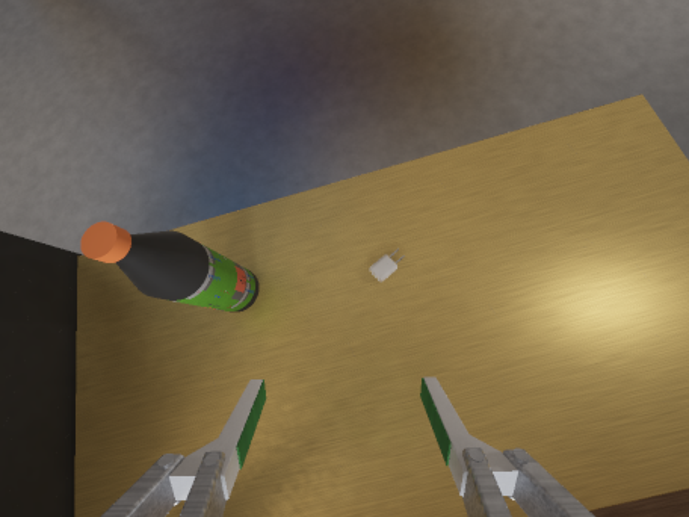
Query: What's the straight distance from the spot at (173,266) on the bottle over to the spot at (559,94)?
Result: Roughly 62.3 inches.
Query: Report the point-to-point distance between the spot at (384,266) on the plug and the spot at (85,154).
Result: Roughly 68.8 inches.
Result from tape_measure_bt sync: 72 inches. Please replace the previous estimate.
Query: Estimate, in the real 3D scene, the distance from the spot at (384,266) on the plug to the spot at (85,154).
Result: 72 inches.
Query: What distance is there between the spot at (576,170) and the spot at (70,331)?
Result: Roughly 33.8 inches.
